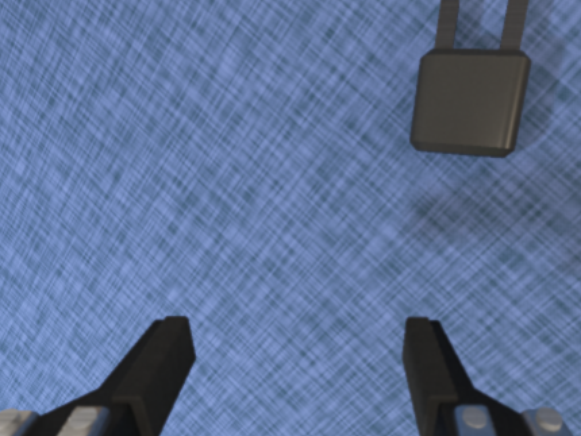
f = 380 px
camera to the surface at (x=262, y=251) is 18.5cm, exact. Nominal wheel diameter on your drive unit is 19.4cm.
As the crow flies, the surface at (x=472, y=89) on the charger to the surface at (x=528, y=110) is 2.7cm.
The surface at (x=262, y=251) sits 18.5cm from the camera.
